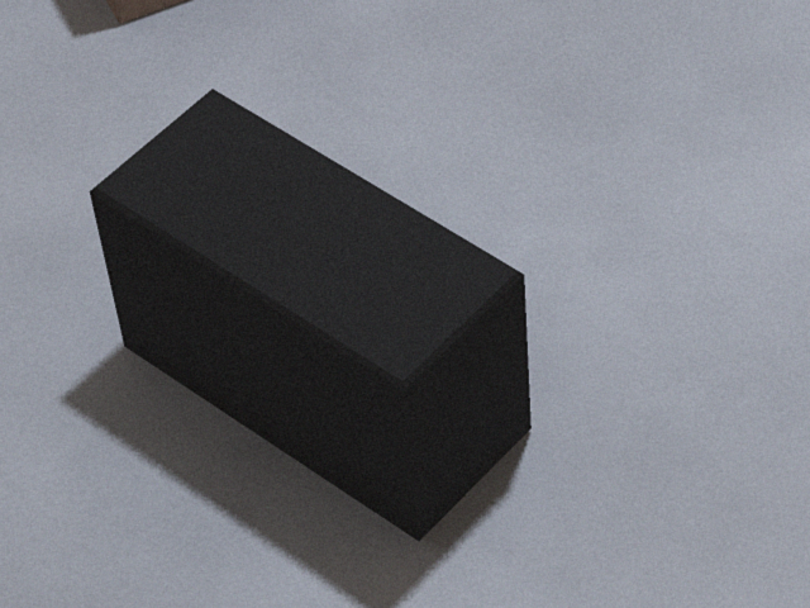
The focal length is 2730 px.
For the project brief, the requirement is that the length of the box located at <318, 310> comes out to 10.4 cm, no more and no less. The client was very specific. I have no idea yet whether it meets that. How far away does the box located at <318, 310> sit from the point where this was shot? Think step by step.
Actual span ≈ 7.7 cm
Endpoints: (113, 171), (519, 439)
Span in the image = √((519 − 113)² + (439 − 171)²) = 486 px
Distance = focal length × actual span / span in the image = 2730 × 7.7 / 486 = 43.3 cm
